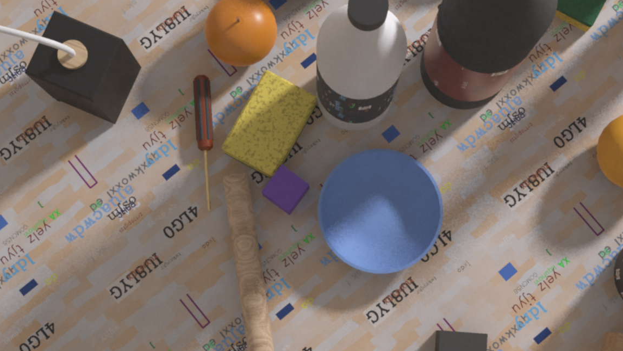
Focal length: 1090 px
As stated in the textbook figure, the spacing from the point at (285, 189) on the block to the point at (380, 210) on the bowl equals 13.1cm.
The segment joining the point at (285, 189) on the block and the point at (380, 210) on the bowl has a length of 13.1cm.
